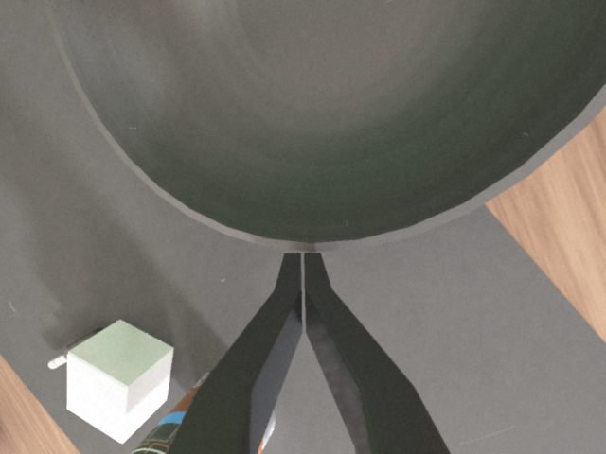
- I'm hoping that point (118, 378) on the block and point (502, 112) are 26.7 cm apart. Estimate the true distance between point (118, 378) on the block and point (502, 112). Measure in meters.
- Roughly 0.209 meters.
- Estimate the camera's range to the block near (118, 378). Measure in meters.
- Roughly 0.188 meters.
